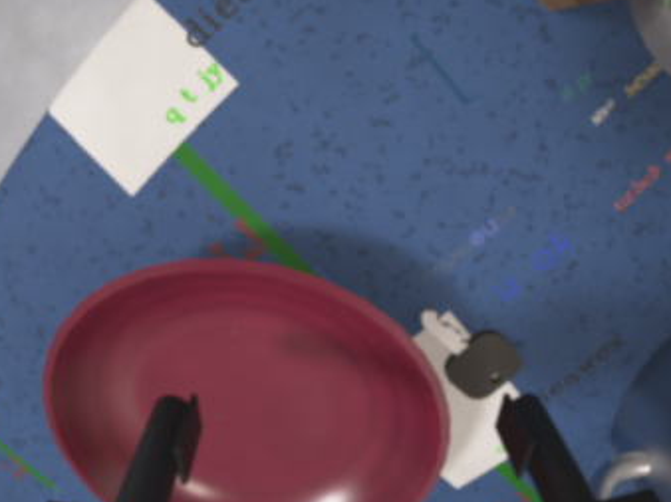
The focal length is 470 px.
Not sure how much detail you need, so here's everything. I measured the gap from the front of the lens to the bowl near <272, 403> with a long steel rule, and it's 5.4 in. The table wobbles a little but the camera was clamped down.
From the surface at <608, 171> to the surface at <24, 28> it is 31.2 in.
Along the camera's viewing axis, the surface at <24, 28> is 22.6 in out.
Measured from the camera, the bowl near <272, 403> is 5.4 in away.
